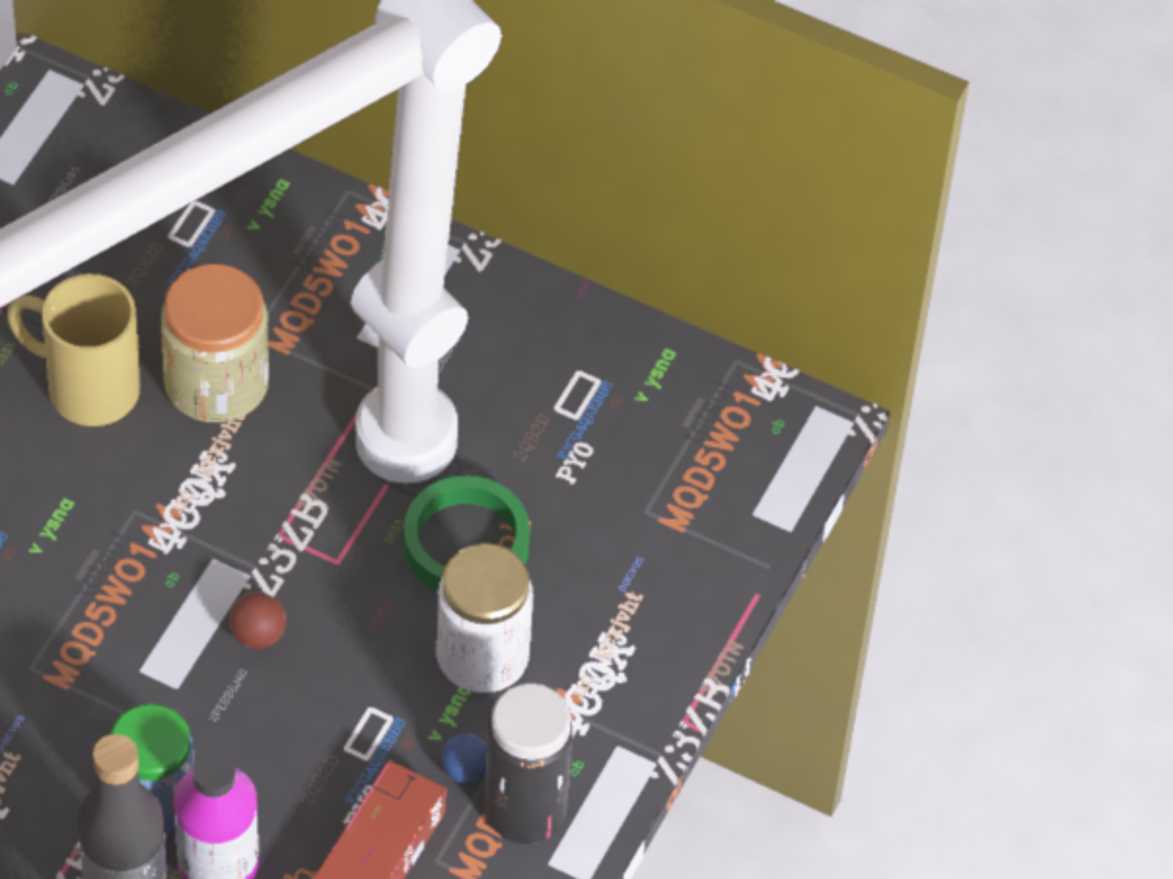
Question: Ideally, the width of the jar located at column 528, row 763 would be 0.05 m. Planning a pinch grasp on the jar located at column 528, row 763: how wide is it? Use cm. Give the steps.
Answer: Distance ~ 354.7 cm
Edge pixels: (486, 761), (569, 766)
Span in the image = sqrt((569 - 486)**2 + (766 - 761)**2) = 83 px
Focal length ~ 4940 px
True span = distance * span in the image / focal length = 354.7 * 83 / 4940 = 6.0 cm
